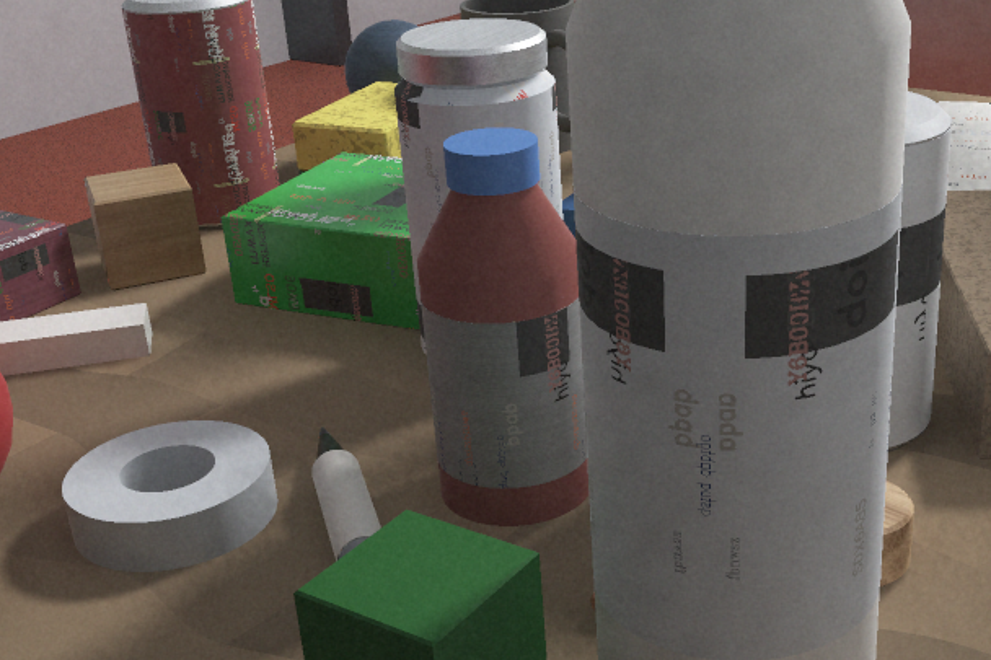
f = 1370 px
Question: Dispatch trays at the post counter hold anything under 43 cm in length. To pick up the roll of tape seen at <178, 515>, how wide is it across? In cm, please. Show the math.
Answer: Depth ≈ 45.7 cm
Opposite edges: (68, 516), (273, 475)
Span in pixels = √((273 − 68)² + (516 − 475)²) = 209 px
Real span = depth × span in pixels / focal length = 45.7 × 209 / 1370 = 7.0 cm
